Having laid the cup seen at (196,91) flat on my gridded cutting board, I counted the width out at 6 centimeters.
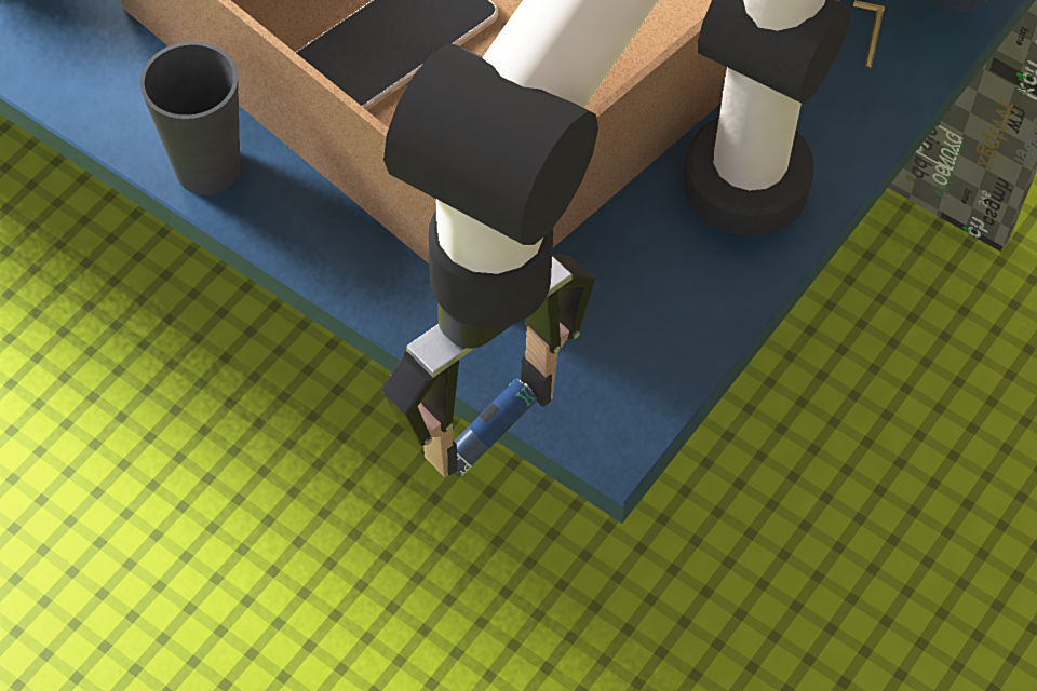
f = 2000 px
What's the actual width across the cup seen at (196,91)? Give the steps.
True size = 6.0 cm (from the question)
So the width is 6.0 cm.
